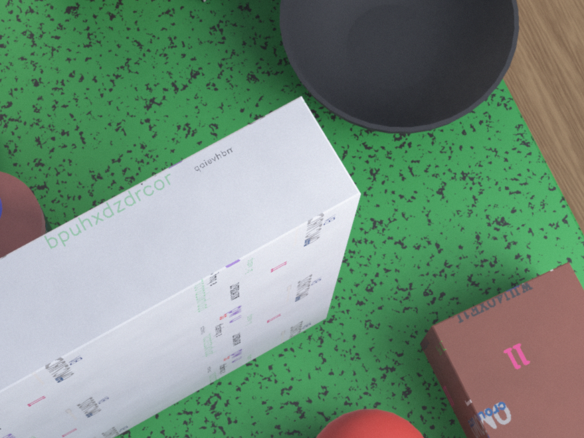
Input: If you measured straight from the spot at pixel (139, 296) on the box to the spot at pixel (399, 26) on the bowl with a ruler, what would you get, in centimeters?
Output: I'd say 41.3 centimeters.
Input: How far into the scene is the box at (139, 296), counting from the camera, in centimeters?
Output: Roughly 64.5 centimeters from the viewpoint.
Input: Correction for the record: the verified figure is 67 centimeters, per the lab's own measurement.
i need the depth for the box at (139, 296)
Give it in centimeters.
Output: The camera is 67 centimeters from the box at (139, 296).
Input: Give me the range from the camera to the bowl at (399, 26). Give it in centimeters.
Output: The camera is 103.6 centimeters from the bowl at (399, 26).
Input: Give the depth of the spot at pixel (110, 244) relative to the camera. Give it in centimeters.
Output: The camera is 67.6 centimeters from the spot at pixel (110, 244).
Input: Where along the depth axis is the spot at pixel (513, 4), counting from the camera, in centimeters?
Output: 98.6 centimeters.
